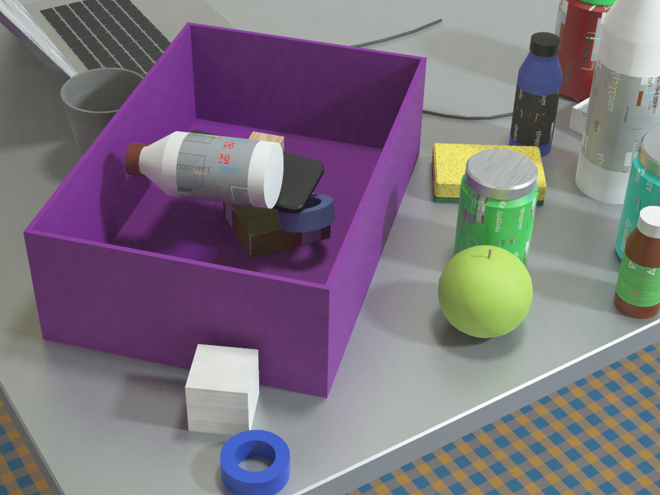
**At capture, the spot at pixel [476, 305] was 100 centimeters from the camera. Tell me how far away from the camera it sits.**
100 centimeters

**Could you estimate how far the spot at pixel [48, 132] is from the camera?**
129.6 centimeters

